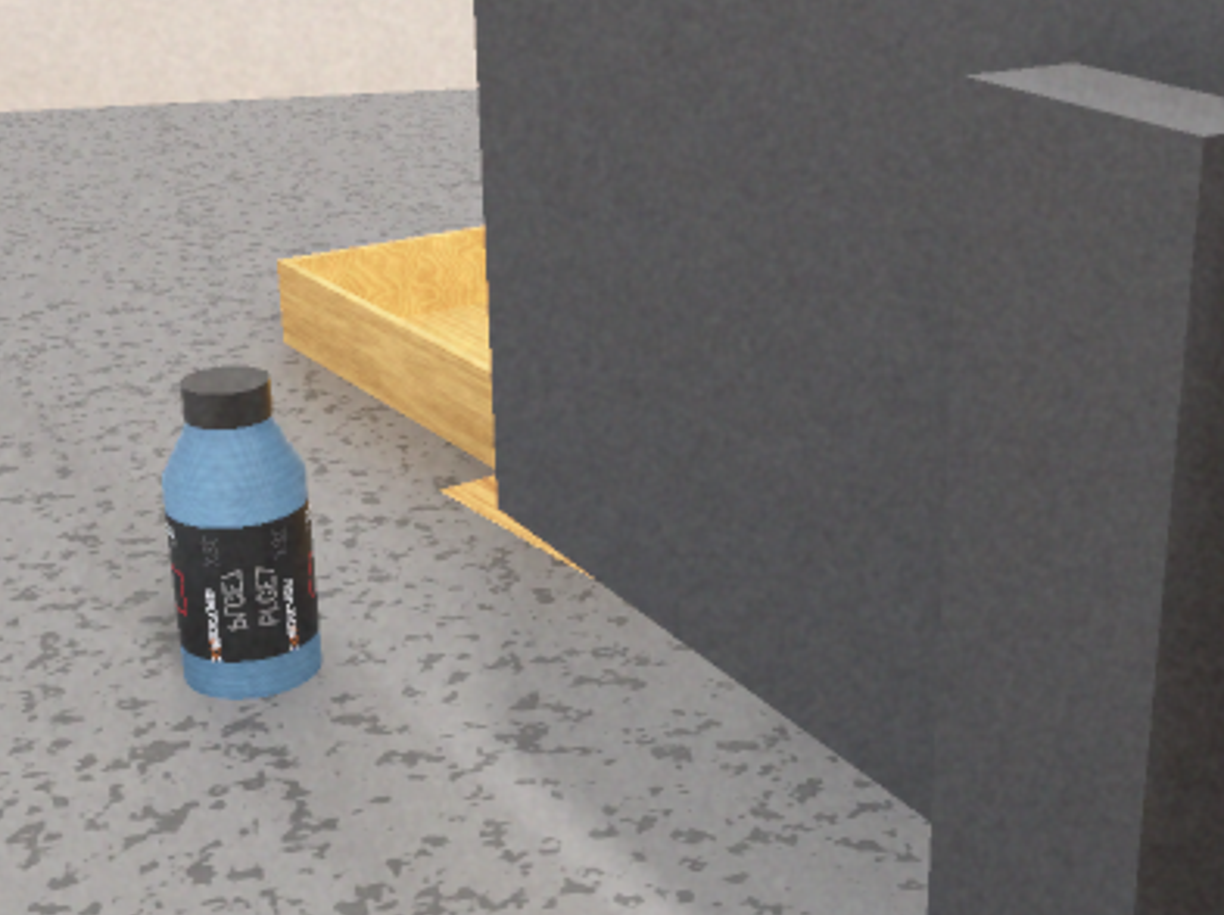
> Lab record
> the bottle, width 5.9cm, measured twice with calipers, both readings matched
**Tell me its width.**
5.9cm

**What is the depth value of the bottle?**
83.1cm

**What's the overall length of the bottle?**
14.7cm

